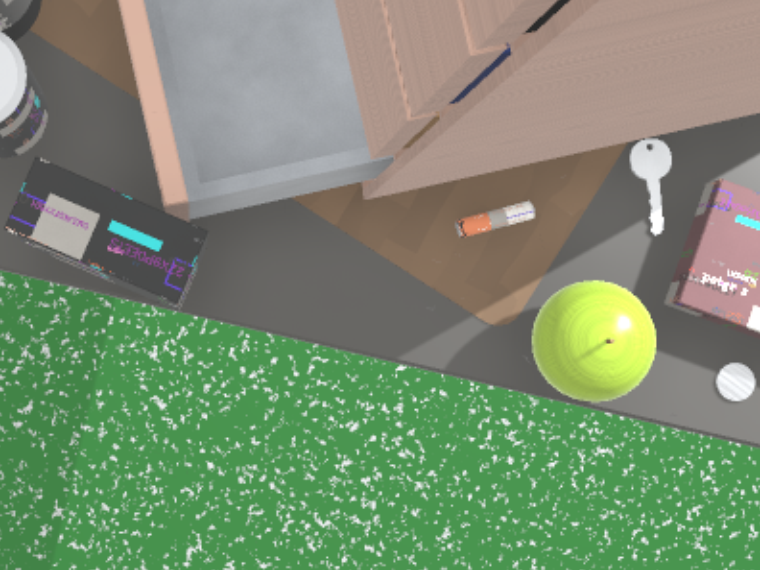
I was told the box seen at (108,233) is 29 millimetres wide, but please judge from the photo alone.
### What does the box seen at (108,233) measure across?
approx. 40 millimetres

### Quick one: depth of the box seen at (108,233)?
approx. 795 millimetres

